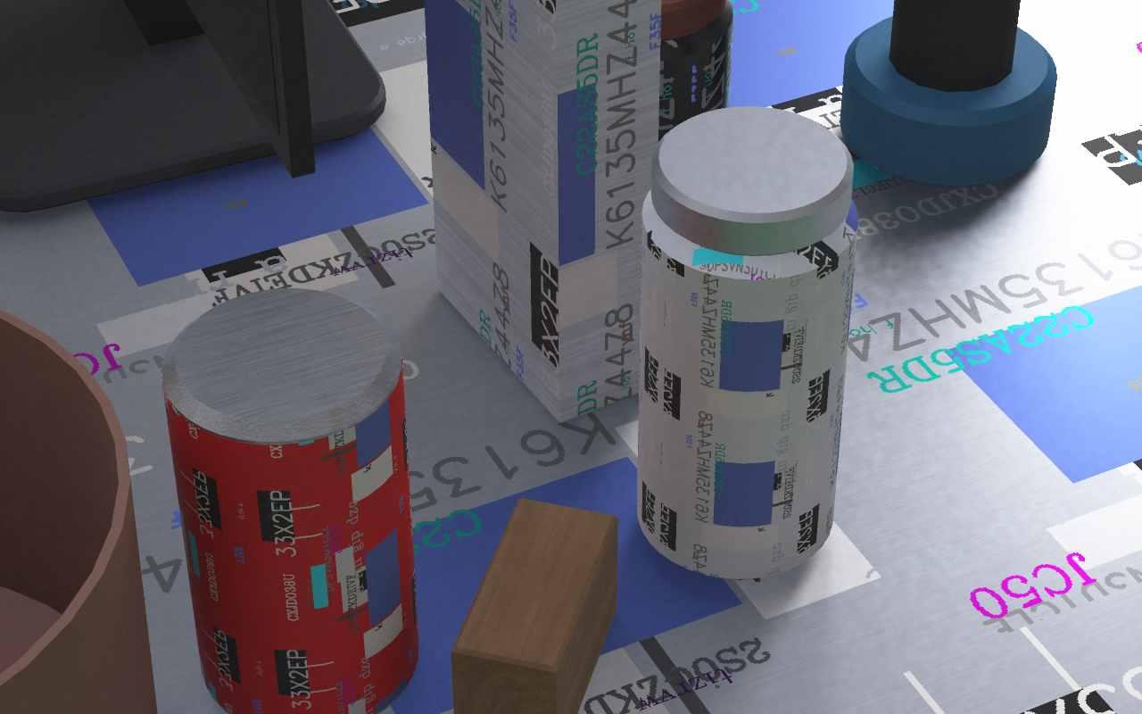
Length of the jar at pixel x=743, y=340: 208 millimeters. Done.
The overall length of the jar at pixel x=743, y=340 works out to 208 millimeters.
